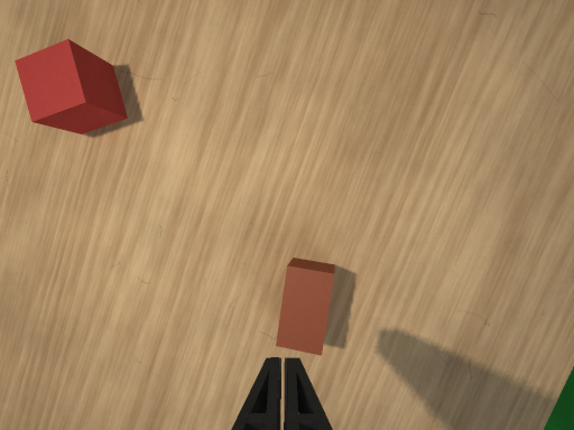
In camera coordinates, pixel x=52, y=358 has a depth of 24.6 cm.
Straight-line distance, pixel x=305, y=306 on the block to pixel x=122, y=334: 14.4 cm.
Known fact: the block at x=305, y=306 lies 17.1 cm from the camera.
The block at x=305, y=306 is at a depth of 17.1 cm.
